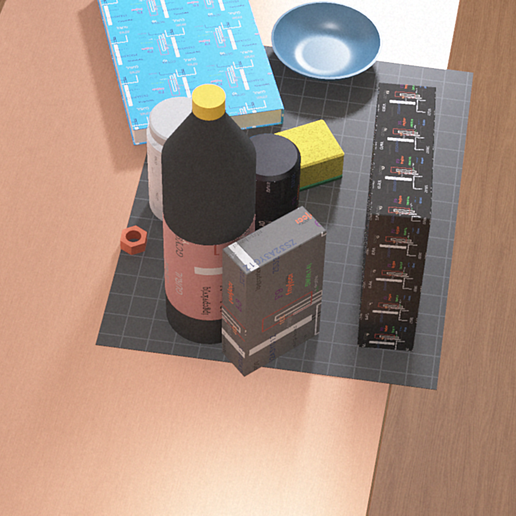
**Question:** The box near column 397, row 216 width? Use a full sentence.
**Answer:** The box near column 397, row 216 measures 0.06 m across.

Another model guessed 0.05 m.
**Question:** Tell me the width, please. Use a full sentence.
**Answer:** The box near column 397, row 216 has a width of 0.06 m.

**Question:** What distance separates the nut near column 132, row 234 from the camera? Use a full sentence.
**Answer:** The z-distance from the camera to the nut near column 132, row 234 is 1.94 m.

